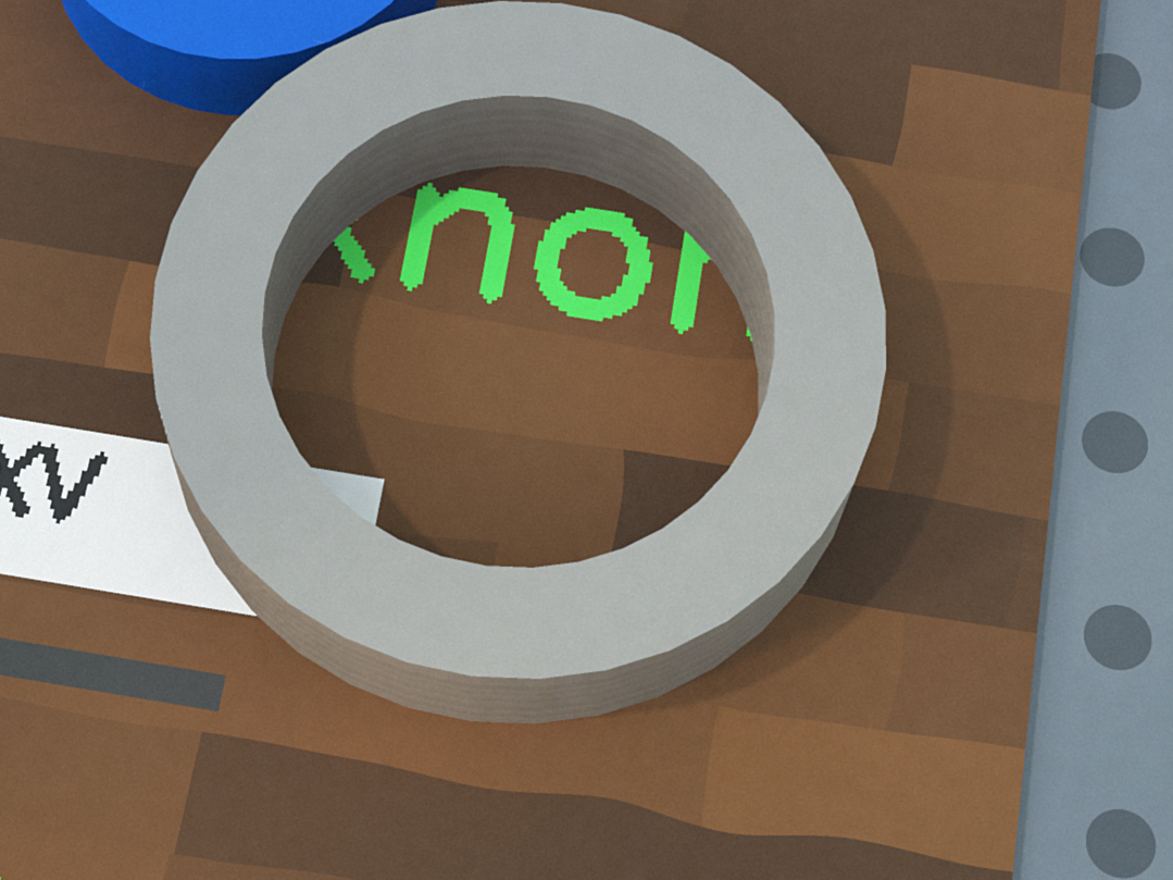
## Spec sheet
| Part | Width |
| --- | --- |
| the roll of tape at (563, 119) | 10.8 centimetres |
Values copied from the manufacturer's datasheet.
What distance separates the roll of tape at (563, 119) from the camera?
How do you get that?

Physical span = 10.8 cm, as given
Opposite edges: (169, 228), (850, 490)
Span in pixels = sqrt((850 - 169)**2 + (490 - 228)**2) = 730 px
Focal length ~ 2810 px
Distance from the camera = focal length * physical span / span in pixels = 2810 * 10.8 / 730 = 41.6 cm
